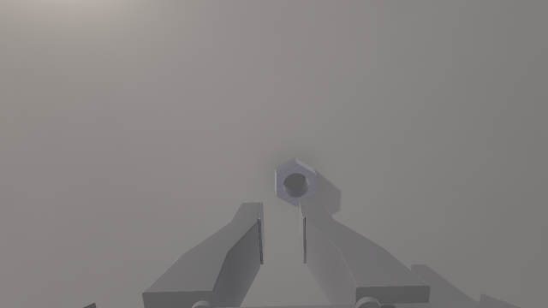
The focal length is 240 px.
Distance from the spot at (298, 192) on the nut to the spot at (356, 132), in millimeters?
56 mm
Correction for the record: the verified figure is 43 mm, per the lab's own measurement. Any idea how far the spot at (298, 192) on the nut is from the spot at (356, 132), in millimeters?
43 mm
